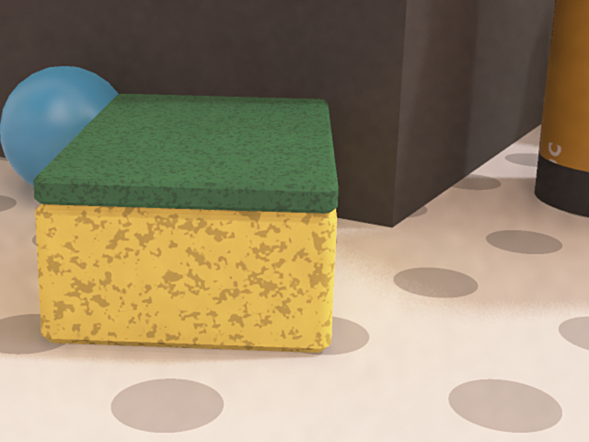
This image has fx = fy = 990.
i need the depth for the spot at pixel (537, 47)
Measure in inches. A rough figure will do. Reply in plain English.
Somewhere near 17 inches.

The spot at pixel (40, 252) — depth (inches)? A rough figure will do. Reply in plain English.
Approximately 8 inches.

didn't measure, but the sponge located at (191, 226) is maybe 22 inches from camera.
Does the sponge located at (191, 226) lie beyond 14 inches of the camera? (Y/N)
N

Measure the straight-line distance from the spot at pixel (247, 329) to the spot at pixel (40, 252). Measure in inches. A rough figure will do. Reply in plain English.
It comes to 2 inches.

